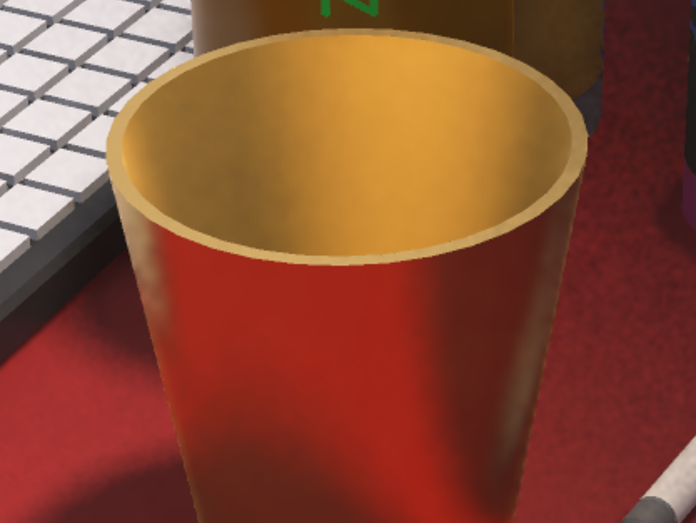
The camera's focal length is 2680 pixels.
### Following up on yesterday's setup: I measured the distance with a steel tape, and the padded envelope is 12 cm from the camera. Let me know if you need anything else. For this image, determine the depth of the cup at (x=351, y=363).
Estimated at 48.2 cm.

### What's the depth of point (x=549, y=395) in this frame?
I'd estimate 59.2 cm.

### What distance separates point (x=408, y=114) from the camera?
Close to 54.7 cm.

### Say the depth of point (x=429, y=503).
Close to 51 cm.

